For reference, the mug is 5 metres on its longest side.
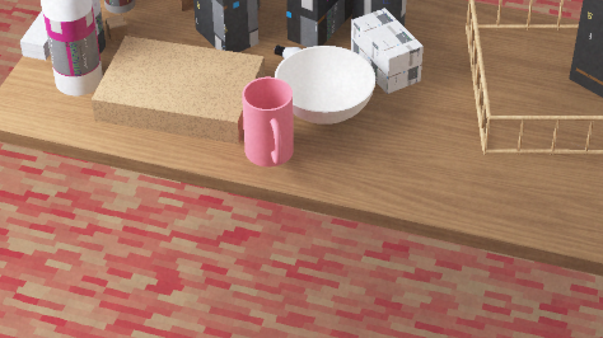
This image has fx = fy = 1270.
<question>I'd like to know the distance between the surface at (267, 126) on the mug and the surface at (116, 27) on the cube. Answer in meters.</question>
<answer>0.4 metres</answer>
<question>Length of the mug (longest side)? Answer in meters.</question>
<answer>I think there's been a mix-up: it looks like 0.13 metres, not 5 metres.</answer>
